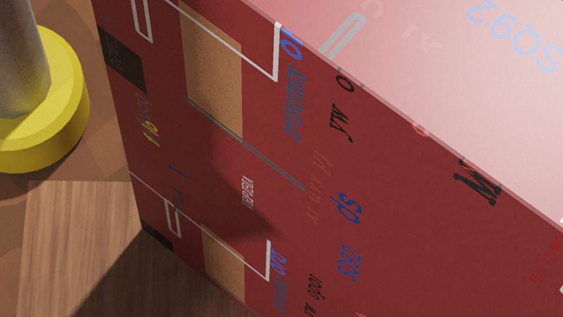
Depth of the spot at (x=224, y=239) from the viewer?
20.9 inches

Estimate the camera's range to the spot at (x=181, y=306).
23.6 inches

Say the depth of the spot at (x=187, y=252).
23.2 inches

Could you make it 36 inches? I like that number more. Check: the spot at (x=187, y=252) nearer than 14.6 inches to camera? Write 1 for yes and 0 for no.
0

